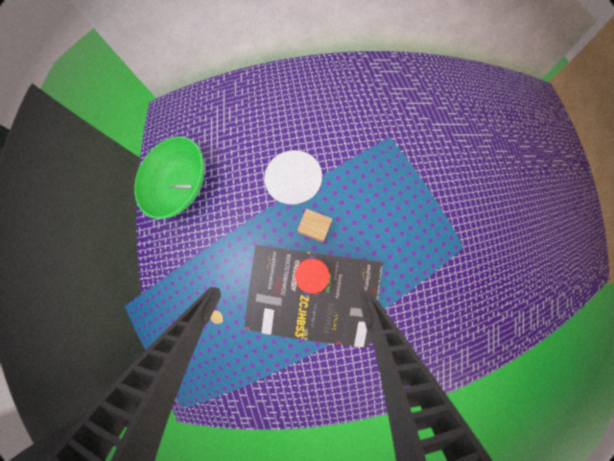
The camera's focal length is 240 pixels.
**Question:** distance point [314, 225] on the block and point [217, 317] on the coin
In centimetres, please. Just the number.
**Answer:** 21

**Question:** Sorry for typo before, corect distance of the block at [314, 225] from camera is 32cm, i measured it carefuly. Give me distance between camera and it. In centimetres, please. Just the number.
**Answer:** 32

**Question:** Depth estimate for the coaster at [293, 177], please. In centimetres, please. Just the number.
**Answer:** 35

